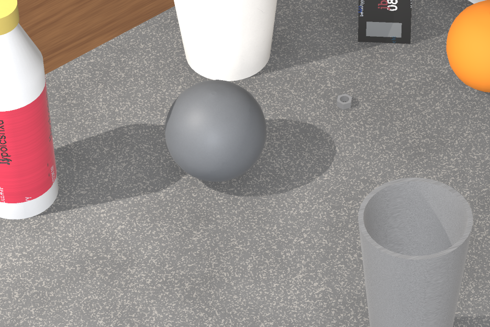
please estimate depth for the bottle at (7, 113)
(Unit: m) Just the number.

1.4

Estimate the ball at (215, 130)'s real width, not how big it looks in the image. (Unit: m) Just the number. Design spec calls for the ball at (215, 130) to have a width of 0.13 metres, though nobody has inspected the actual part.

0.07

